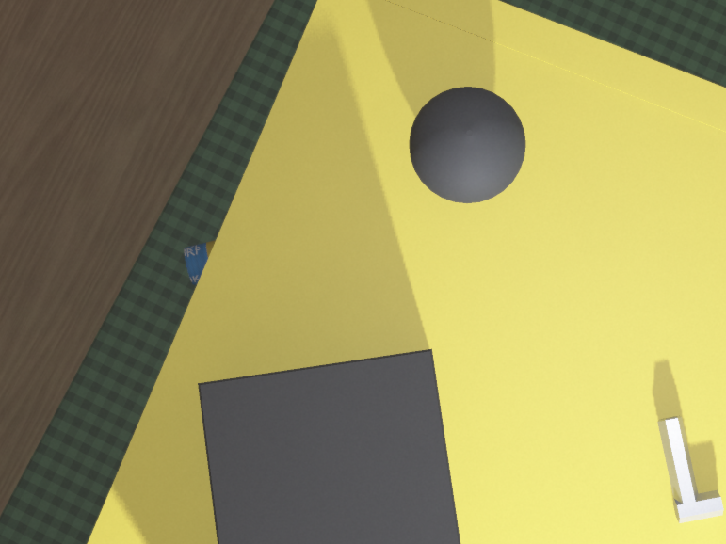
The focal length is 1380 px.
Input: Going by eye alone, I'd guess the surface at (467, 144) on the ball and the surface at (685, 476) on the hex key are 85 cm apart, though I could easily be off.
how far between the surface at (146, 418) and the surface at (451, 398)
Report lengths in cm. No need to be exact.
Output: Approximately 12 cm.
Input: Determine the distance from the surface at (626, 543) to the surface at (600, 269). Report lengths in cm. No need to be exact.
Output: Approximately 10 cm.
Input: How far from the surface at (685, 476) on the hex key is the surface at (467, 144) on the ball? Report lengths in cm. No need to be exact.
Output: Approximately 15 cm.
